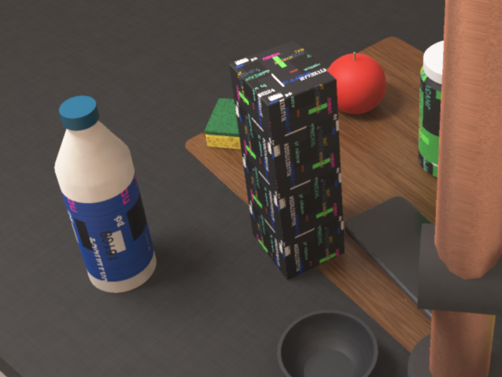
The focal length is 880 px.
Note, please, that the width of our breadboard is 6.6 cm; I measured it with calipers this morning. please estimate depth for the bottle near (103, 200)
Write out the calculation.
Real span ≈ 6.2 cm
Endpoints: (65, 202), (138, 184)
Span in pixels = √((138 - 65)² + (202 - 184)²) = 75 px
Distance from the camera = focal length × real span / span in pixels = 880 × 6.2 / 75 = 72.7 cm
